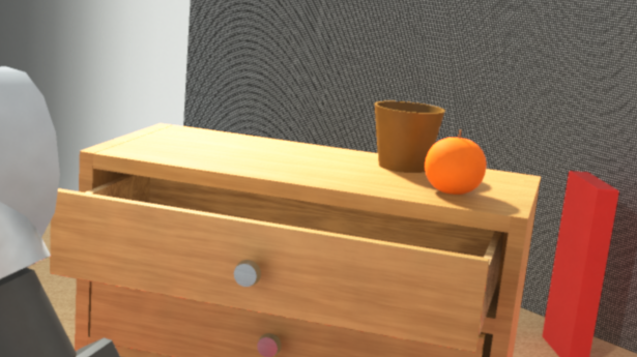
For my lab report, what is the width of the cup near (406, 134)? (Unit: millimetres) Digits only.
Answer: 71
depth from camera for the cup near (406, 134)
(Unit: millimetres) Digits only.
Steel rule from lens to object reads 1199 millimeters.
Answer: 1199
